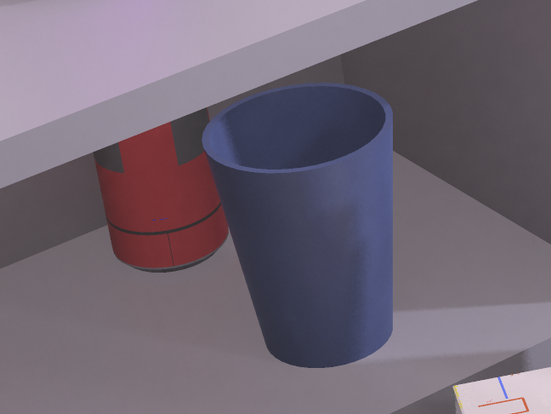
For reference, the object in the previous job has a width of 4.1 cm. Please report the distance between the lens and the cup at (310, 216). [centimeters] approx. 94.2 cm
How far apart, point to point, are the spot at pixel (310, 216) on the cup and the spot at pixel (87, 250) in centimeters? approx. 18.9 cm
